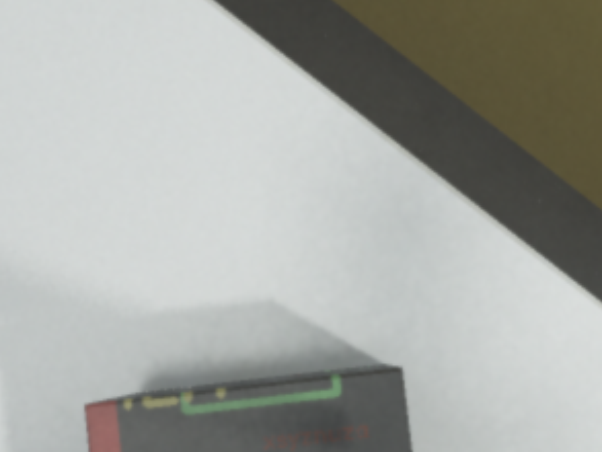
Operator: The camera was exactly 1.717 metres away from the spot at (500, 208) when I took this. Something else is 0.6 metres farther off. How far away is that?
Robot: 2.317 metres
